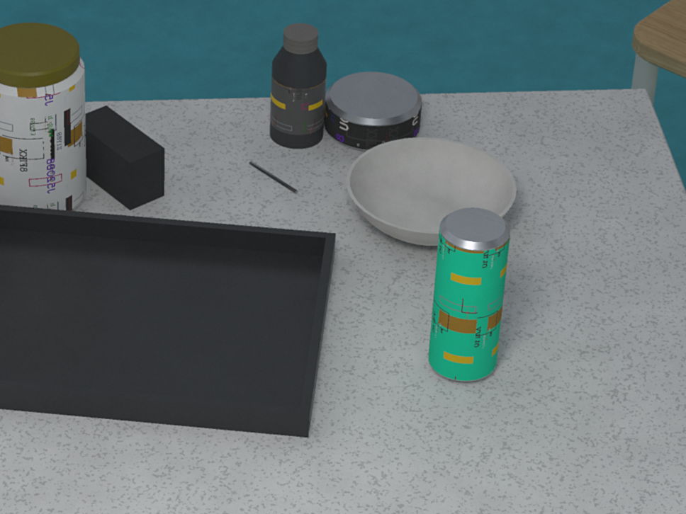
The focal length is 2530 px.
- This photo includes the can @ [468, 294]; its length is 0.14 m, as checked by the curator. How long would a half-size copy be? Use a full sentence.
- It works out to 0.07 m.
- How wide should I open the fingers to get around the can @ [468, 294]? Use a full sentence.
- In reality, the can @ [468, 294] is 0.05 m wide.
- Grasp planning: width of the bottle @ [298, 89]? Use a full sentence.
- Measured across, the bottle @ [298, 89] comes to 0.05 m.
